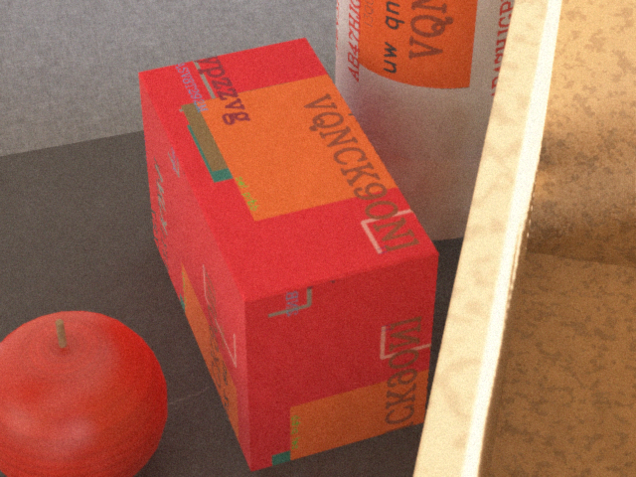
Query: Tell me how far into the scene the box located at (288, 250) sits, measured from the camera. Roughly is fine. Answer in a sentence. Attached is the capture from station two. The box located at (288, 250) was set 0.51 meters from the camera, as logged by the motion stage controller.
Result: The depth at the box located at (288, 250) is 0.51 meters.
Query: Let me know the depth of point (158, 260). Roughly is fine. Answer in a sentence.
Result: The range from the camera to point (158, 260) is 0.64 meters.
